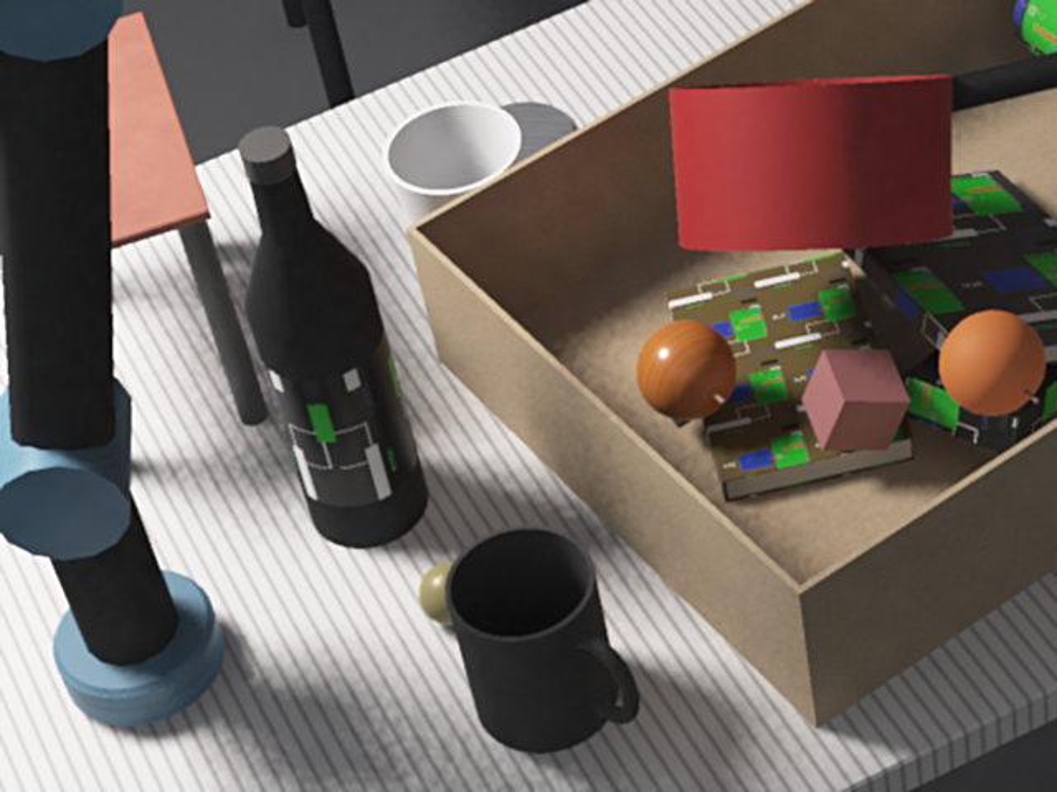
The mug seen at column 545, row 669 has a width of 0.09 m.
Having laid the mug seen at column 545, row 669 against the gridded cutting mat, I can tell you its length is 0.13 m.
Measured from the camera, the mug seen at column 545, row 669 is 1.52 m away.
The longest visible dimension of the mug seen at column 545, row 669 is 0.13 m.
